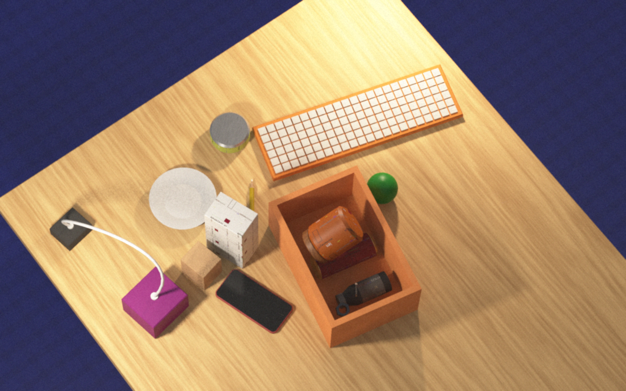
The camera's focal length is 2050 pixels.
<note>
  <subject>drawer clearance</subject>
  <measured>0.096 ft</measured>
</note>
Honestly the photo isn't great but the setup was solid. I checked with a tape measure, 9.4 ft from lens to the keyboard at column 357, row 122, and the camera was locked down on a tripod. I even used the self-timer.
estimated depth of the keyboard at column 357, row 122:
9.4 ft
